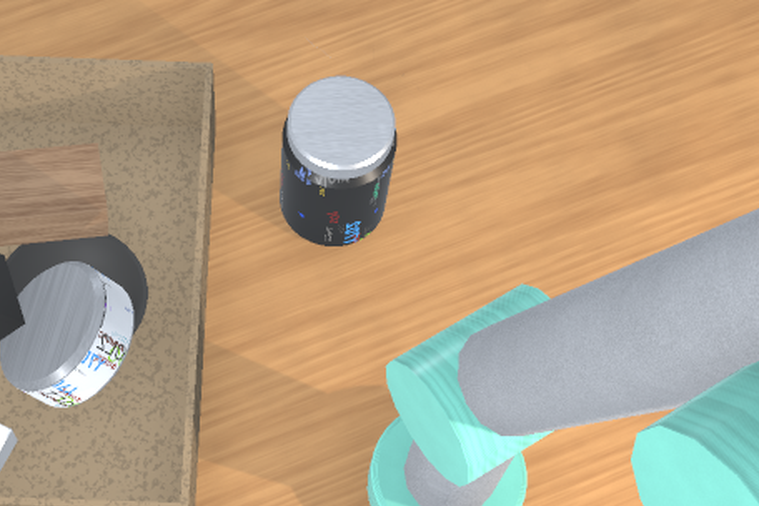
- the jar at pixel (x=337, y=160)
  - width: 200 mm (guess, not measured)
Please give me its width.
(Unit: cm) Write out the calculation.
Depth ≈ 84.8 cm
Opposite edges: (281, 159), (392, 163)
Apparent size = √((392 − 281)² + (163 − 159)²) = 111 px
Focal length ≈ 1370 px
Real size = depth × apparent size / focal length = 84.8 × 111 / 1370 = 6.9 cm
